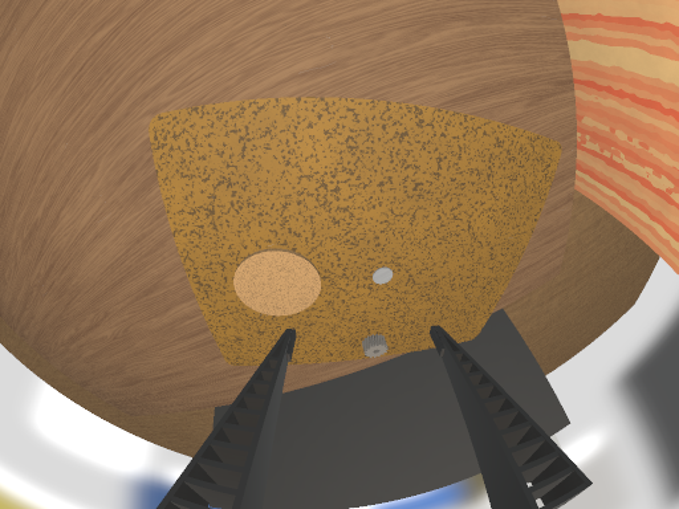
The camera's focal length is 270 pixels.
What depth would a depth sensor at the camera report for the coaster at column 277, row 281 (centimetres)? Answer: 24.6 centimetres
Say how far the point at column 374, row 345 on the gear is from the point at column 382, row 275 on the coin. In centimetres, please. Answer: 10.4 centimetres
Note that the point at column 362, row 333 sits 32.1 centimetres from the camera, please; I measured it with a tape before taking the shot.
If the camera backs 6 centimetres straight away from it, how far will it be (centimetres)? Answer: 38.1 centimetres
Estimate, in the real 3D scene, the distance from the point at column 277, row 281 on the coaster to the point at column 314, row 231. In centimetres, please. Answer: 6.3 centimetres
